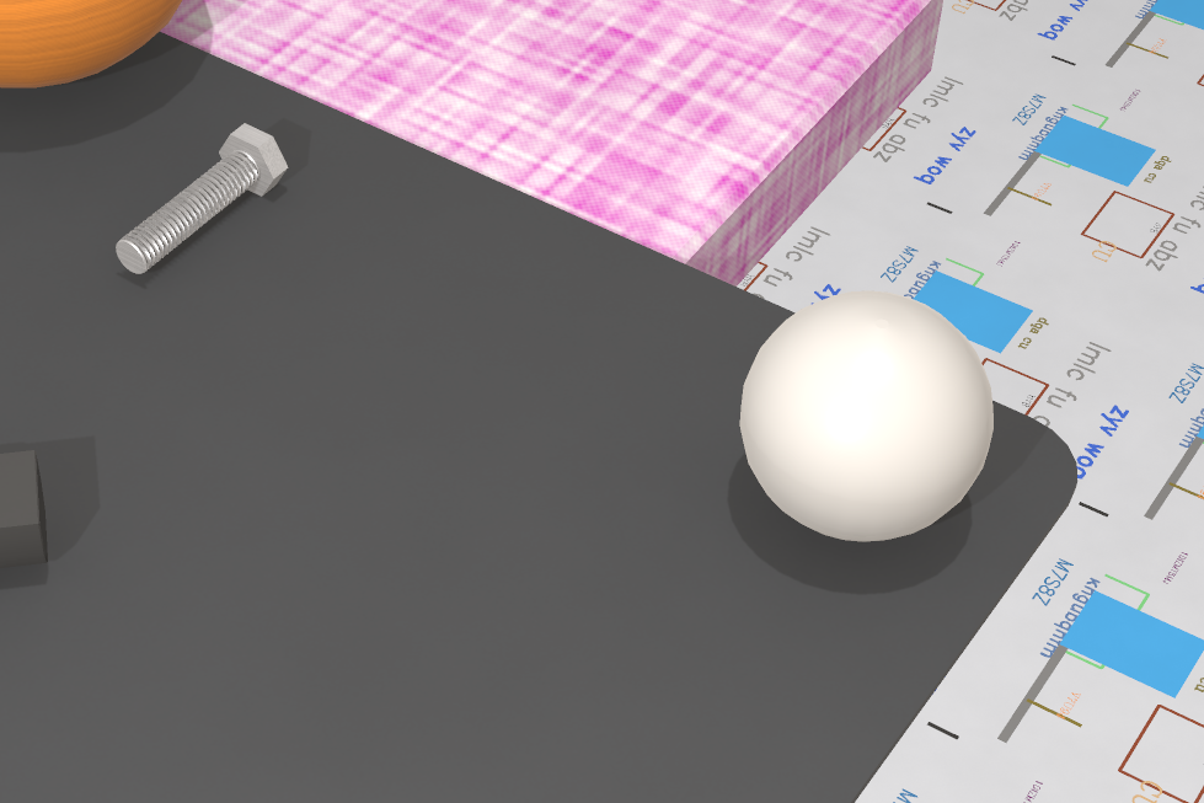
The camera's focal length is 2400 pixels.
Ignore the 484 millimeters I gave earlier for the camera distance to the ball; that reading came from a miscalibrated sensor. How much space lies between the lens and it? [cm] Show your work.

Actual span ≈ 4.2 cm
Endpoints: (777, 506), (955, 328)
Span in the image = √((955 - 777)² + (506 - 328)²) = 252 px
Distance = focal length · actual span / span in the image = 2400 · 4.2 / 252 = 40.0 cm
